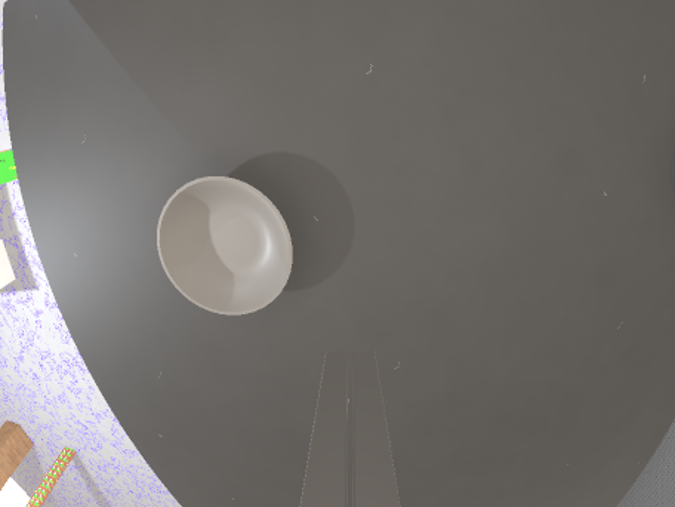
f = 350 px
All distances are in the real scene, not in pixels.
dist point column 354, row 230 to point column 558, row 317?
roughly 24.7 centimeters
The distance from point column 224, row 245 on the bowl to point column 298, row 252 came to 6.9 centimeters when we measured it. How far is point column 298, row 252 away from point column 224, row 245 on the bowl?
6.9 centimeters
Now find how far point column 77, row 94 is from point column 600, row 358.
roughly 67.2 centimeters
